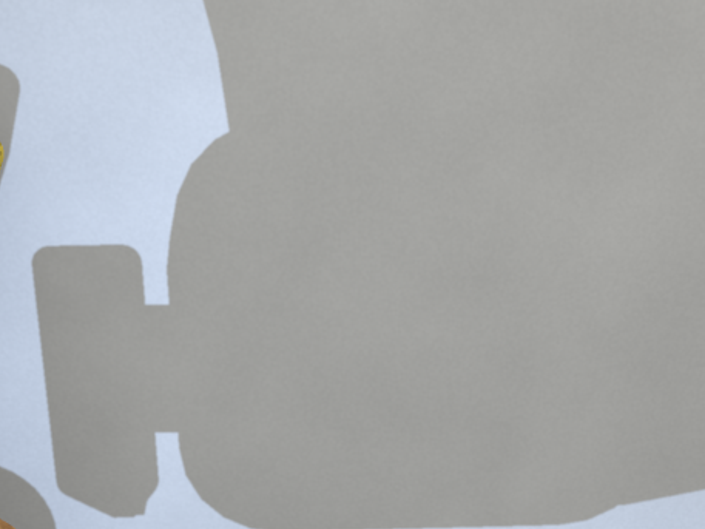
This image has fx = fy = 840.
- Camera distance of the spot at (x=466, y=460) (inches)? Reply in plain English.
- I'd say 5.9 inches.
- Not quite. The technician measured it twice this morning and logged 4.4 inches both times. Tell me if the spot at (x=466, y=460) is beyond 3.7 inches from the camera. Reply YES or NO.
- YES
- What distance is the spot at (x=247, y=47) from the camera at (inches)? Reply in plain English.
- 3.8 inches from the camera.
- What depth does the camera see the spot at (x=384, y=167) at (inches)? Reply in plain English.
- The camera is 4 inches from the spot at (x=384, y=167).
